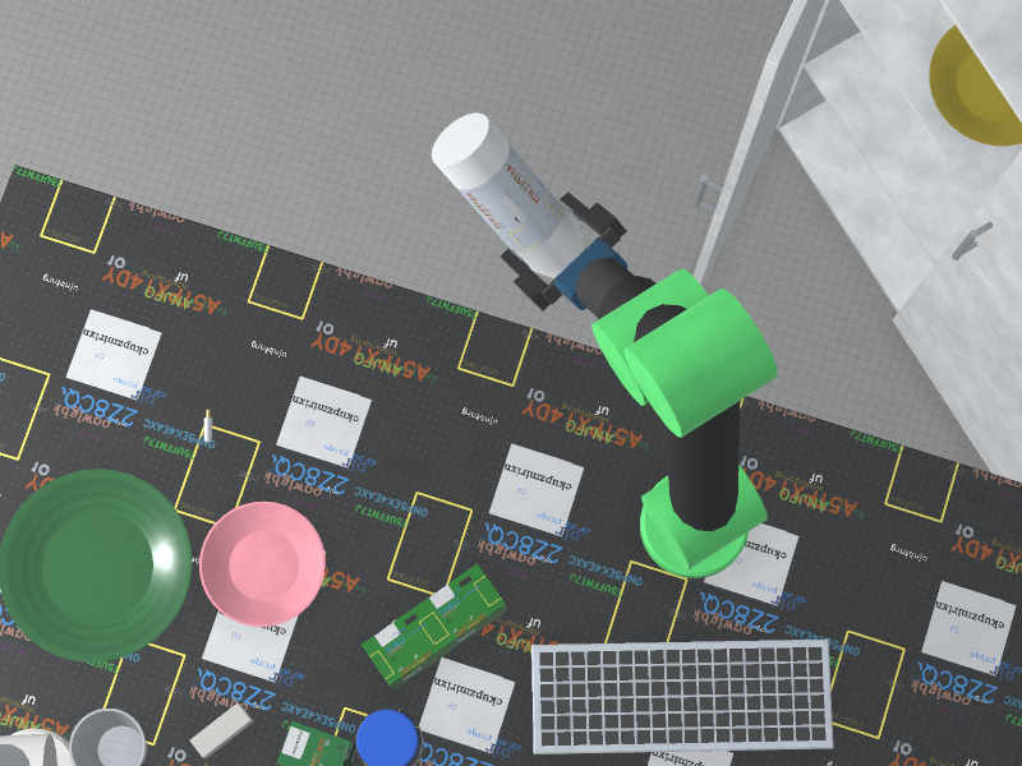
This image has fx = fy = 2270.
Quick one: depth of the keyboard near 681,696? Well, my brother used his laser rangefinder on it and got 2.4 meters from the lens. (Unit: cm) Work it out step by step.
Distance from the camera ≈ 240.0 cm, as given
So the depth is 240.0 cm.
